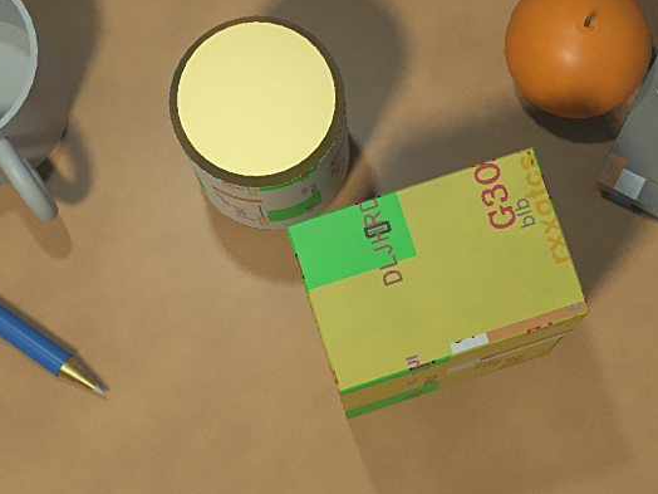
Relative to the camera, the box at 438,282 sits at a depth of 25 in.
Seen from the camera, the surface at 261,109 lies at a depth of 27 in.
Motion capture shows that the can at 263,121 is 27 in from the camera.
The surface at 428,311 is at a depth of 24 in.
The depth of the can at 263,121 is 27 in.
